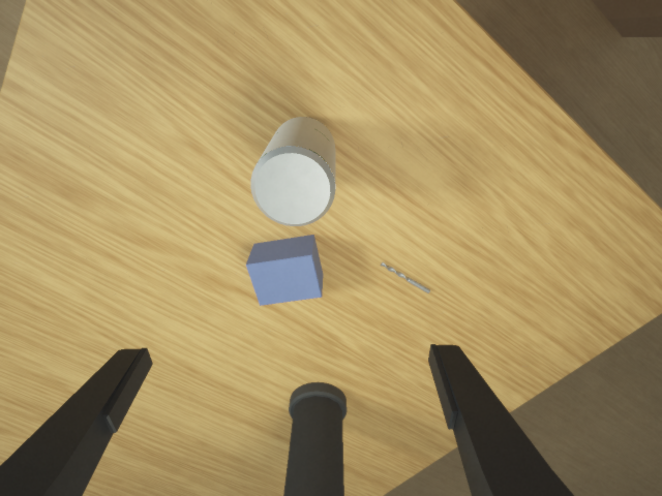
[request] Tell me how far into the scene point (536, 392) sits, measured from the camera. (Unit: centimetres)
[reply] 57.7cm.
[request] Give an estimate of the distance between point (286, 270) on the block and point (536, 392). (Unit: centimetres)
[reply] 44.8cm.
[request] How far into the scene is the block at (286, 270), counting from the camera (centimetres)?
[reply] 41.1cm.
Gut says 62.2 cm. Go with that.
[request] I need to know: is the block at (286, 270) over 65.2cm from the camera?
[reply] No.
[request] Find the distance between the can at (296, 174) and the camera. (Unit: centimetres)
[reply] 28.2cm.
